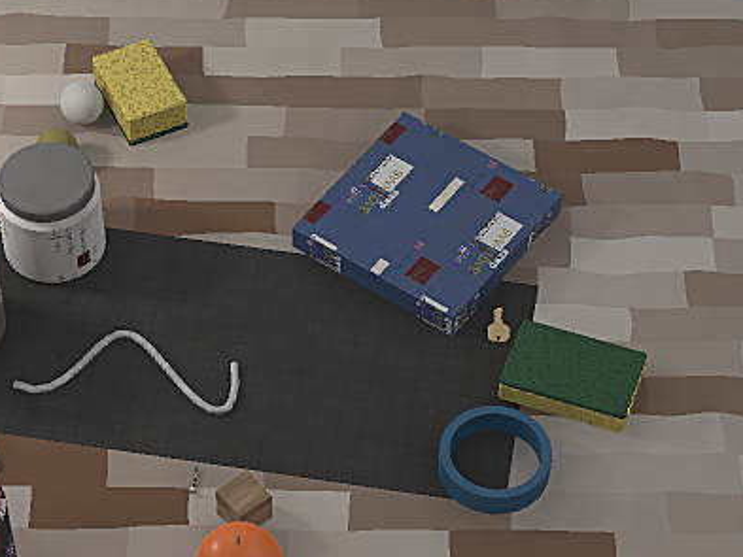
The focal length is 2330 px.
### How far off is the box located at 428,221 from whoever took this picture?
2.05m

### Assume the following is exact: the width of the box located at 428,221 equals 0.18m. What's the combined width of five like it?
0.9m

